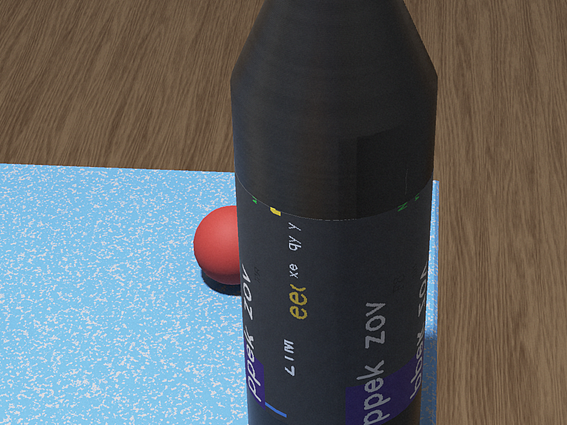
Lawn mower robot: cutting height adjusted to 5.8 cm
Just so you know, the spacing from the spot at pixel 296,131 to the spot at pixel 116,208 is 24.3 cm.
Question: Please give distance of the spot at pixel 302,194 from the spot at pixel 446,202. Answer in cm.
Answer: Approx. 123.4 cm

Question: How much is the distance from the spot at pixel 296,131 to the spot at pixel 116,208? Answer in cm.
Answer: 24.3 cm

